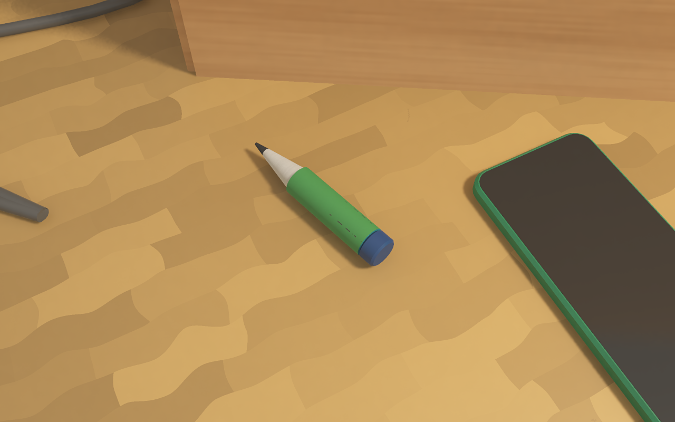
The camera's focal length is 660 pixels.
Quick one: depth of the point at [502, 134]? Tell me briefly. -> The point at [502, 134] sits about 33.7 cm away.
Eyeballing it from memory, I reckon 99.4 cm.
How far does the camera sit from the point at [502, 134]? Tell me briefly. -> Approximately 33.7 cm.
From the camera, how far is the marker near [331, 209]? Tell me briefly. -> The marker near [331, 209] sits about 29.5 cm away.
